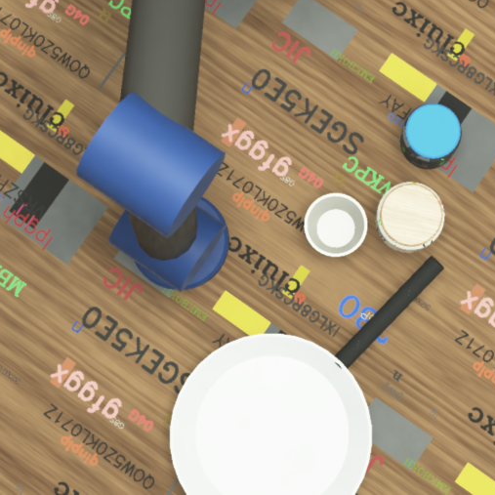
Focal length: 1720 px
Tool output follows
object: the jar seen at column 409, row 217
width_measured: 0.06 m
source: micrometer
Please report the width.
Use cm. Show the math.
Physical span = 6.0 cm, as given
There's nothing to calculate: the width is 6.0 cm.
